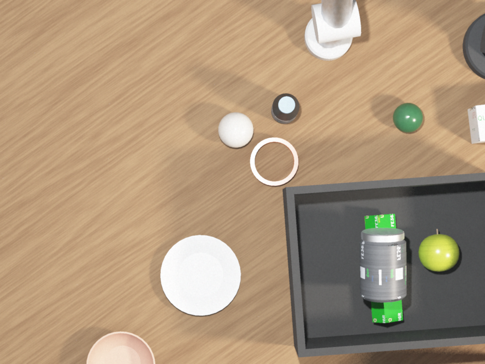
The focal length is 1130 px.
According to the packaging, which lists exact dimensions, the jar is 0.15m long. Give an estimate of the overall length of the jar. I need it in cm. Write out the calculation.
Actual size: about 15.0 cm (given)
There's nothing to calculate: the length is 15.0 cm.
